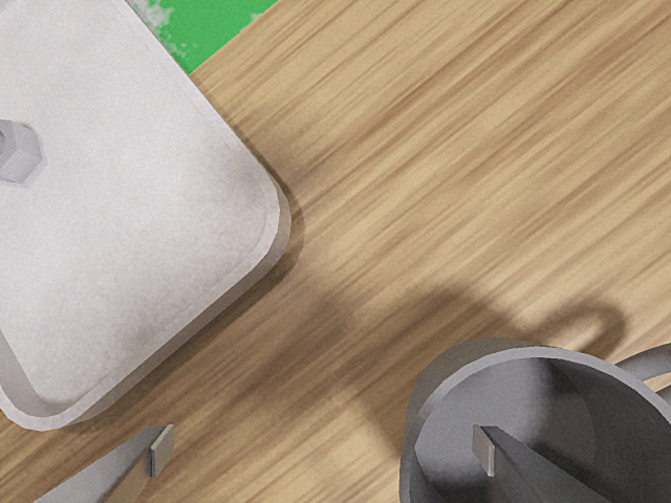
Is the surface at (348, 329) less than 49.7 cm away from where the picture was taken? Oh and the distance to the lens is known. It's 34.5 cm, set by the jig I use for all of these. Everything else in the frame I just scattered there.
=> yes
